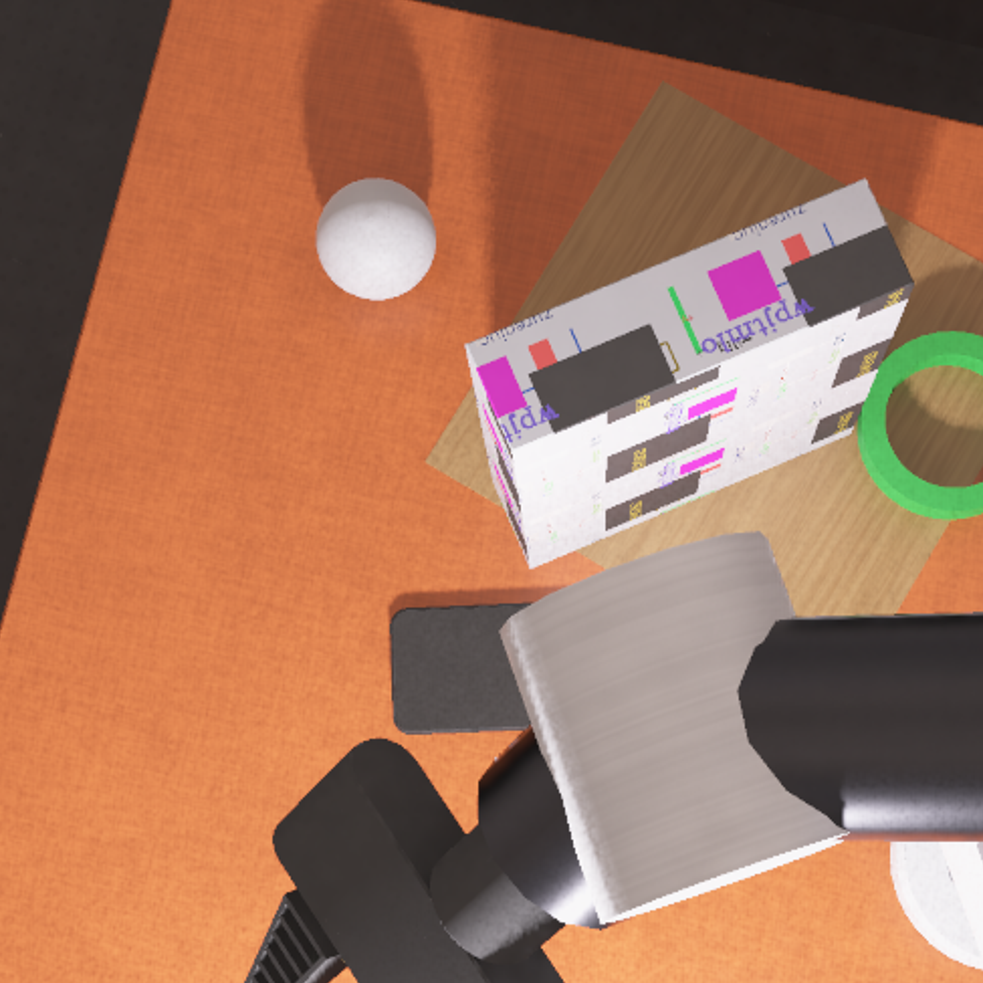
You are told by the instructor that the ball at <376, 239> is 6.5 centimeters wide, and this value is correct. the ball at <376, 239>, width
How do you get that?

True span = 6.5 cm (your figure)
There's nothing to calculate: the width is 6.5 cm.
